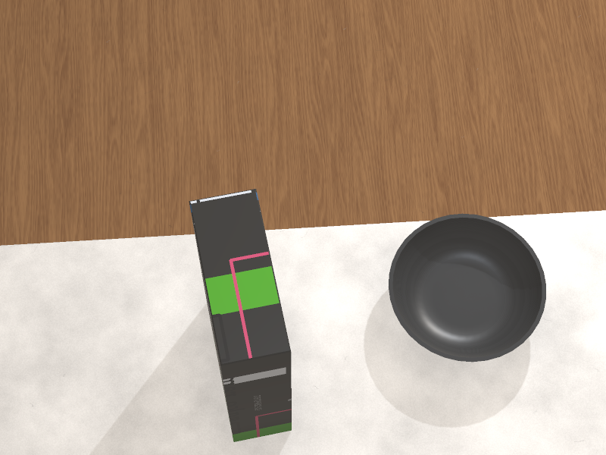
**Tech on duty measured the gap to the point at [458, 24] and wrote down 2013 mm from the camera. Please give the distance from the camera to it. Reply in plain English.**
The point at [458, 24] sits 2013 mm from the camera.

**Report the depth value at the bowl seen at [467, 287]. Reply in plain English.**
The depth of the bowl seen at [467, 287] is 955 mm.

